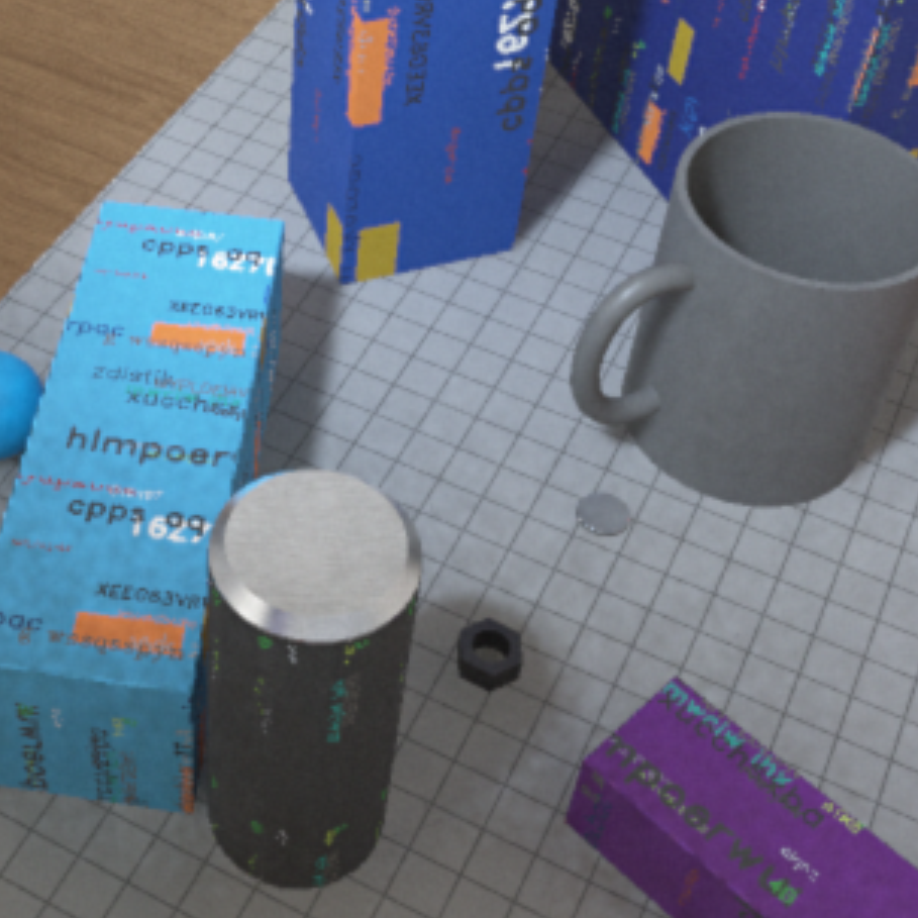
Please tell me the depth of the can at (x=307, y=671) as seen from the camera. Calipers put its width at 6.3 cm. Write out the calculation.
Physical size ≈ 6.3 cm (your figure)
Opposite edges: (207, 677), (404, 682)
Apparent size = √((404 − 207)² + (682 − 677)²) = 197 px
Focal length ≈ 1700 px
Distance from the camera = focal length × physical size ÷ apparent size = 1700 × 6.3 ÷ 197 = 54.4 cm
